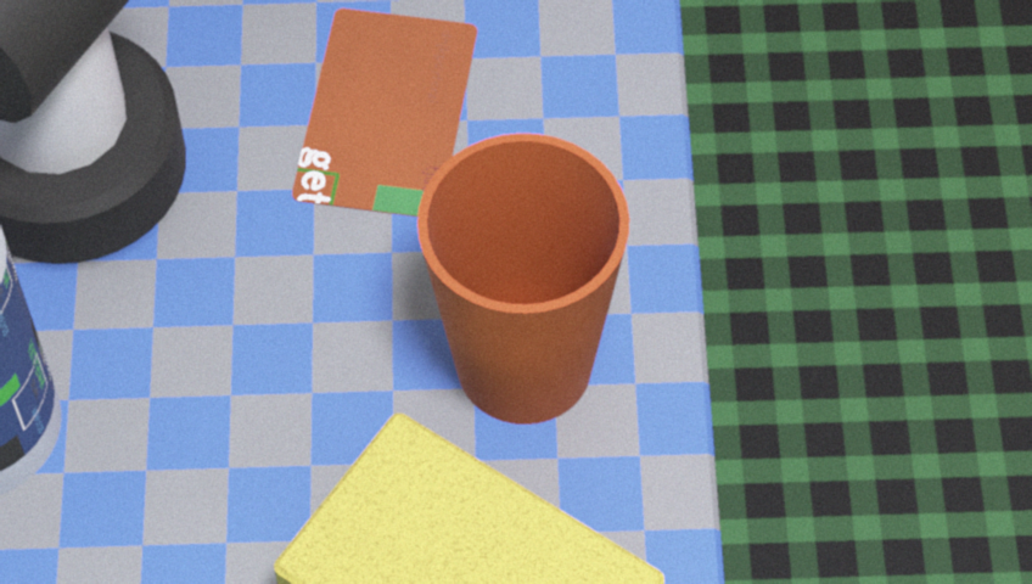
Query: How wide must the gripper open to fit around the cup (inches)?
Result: 2.4
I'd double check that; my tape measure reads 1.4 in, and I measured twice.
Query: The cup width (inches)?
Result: 1.4
